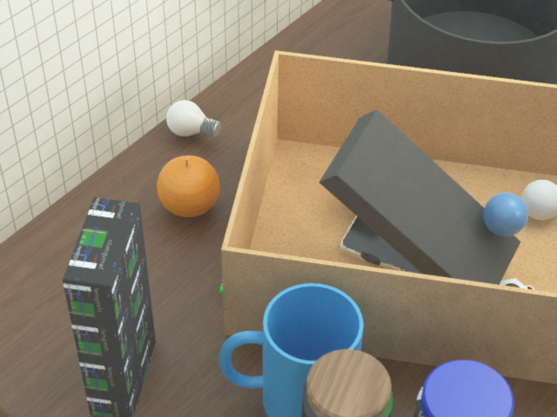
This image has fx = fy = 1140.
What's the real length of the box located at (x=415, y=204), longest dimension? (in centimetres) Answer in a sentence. The longest visible dimension of the box located at (x=415, y=204) is 19.3 centimetres.
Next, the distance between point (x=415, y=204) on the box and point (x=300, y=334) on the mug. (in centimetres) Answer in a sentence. The segment joining point (x=415, y=204) on the box and point (x=300, y=334) on the mug has a length of 15.4 centimetres.
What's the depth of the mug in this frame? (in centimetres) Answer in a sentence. The mug is at a depth of 98.1 centimetres.
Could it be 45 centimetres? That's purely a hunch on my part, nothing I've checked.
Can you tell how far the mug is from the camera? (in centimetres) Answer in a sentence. The distance from the camera to the mug is 98.1 centimetres.
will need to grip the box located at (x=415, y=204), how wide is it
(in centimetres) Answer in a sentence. The box located at (x=415, y=204) measures 8.4 centimetres across.
